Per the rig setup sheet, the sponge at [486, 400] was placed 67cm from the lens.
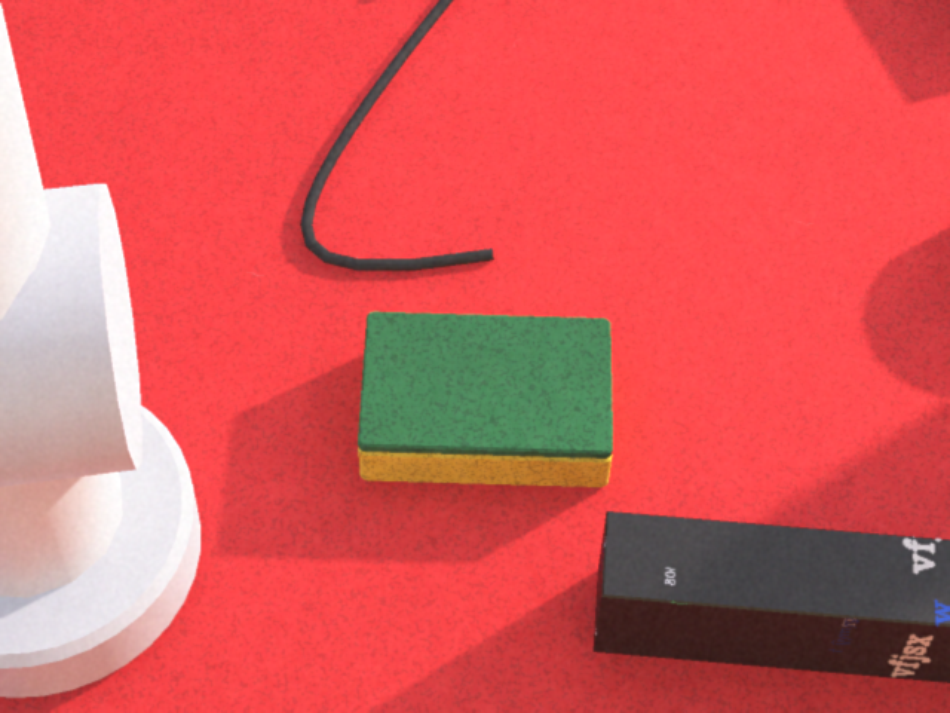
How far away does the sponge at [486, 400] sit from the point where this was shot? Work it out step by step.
Depth: about 67.0 cm (given)
Answer: 67.0 cm
